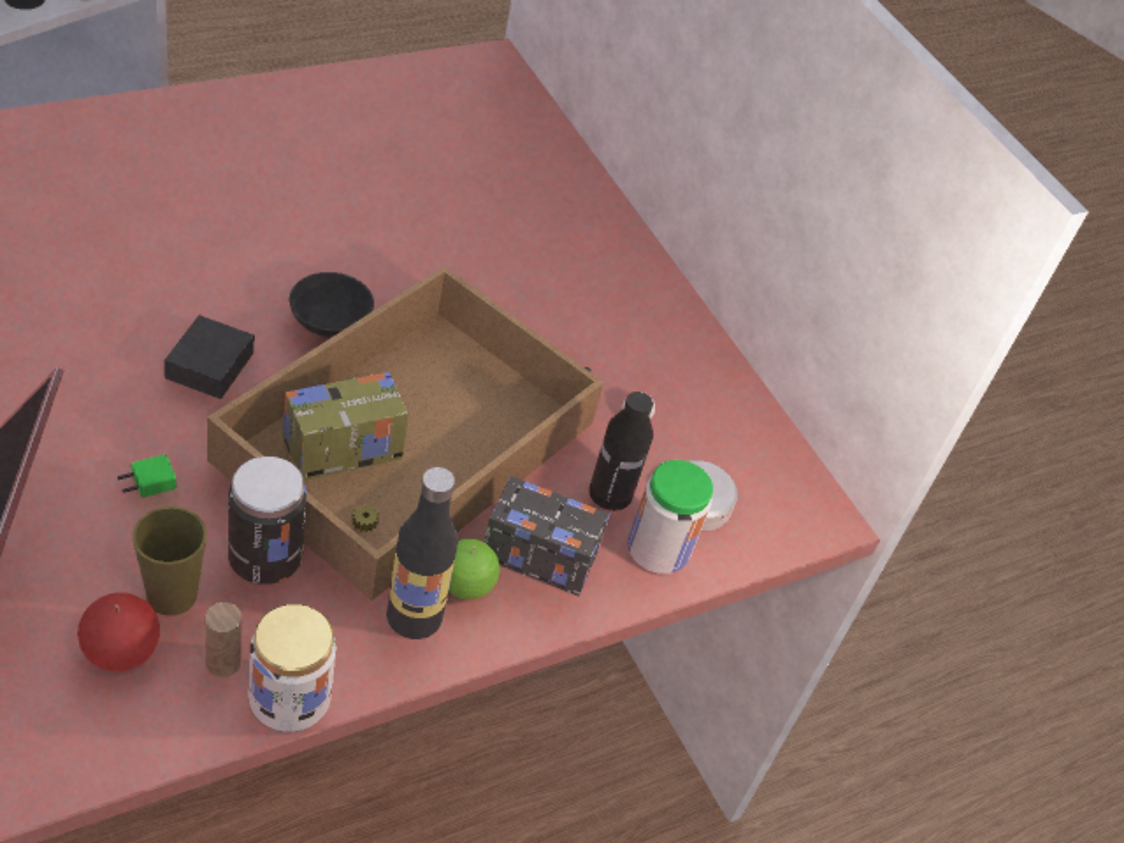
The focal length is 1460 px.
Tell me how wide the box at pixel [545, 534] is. 0.12 m
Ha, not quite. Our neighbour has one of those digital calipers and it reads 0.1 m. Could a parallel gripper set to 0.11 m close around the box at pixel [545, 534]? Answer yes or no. Yes
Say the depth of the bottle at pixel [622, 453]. 1.34 m
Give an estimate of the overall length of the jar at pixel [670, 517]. 0.11 m
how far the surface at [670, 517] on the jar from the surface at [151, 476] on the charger 0.47 m
